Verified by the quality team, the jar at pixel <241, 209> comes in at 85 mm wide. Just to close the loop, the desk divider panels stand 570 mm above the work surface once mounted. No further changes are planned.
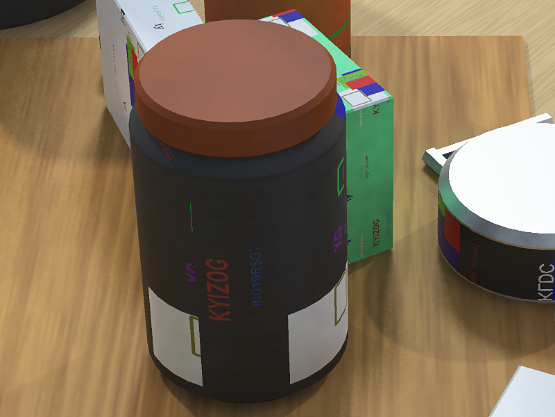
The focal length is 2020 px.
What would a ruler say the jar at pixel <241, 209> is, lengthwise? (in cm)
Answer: approx. 15.8 cm
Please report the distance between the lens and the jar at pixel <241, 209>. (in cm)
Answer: approx. 78 cm
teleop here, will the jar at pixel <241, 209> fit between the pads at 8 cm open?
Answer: no
